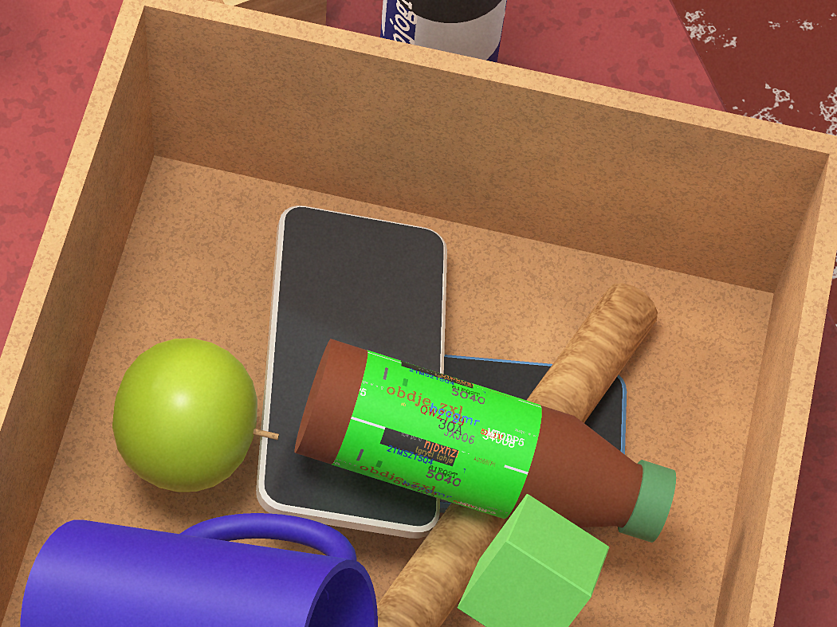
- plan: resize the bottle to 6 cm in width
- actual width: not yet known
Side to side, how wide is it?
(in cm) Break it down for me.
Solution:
Depth ~ 94.8 cm
Edges: (471, 508), (507, 395)
Span in the image = sqrt((507 - 471)**2 + (508 - 395)**2) = 119 px
Focal length ~ 2450 px
True span = depth * span in the image / focal length = 94.8 * 119 / 2450 = 4.6 cm
